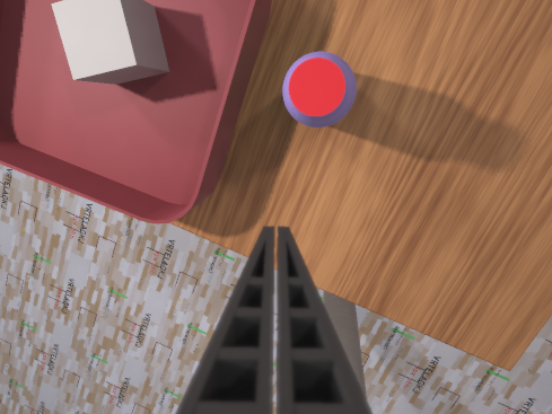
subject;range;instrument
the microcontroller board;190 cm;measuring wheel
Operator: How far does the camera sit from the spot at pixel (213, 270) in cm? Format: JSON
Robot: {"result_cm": 122.4}
